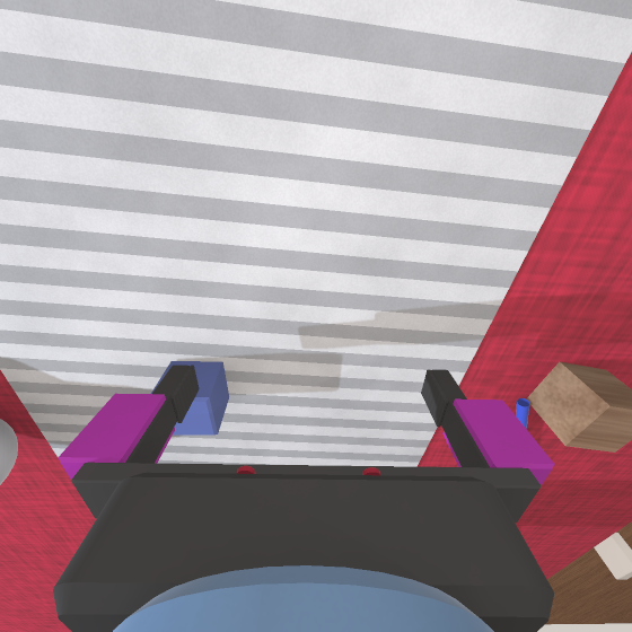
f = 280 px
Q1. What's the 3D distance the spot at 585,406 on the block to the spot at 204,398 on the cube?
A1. I get 19.3 cm.

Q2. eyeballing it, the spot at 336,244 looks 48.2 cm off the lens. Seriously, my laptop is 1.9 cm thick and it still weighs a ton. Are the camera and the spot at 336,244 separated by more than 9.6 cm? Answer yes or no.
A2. Yes.

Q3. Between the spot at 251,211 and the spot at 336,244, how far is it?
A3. 3.8 cm

